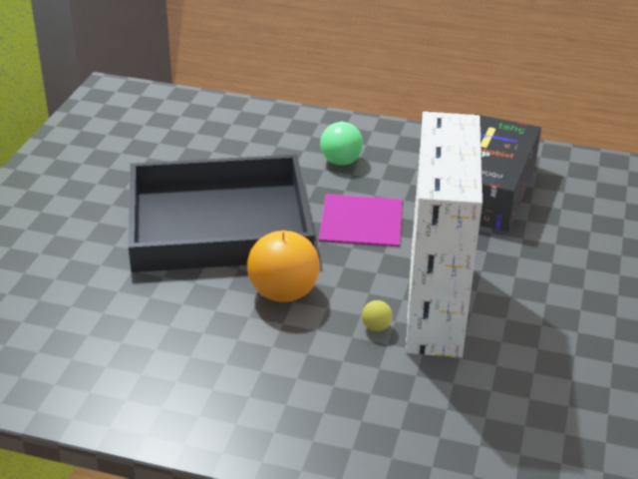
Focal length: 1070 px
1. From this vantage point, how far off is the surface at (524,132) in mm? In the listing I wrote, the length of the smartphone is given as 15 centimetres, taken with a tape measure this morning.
roughly 1401 millimetres
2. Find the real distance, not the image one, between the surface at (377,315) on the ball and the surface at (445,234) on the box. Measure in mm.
roughly 148 millimetres
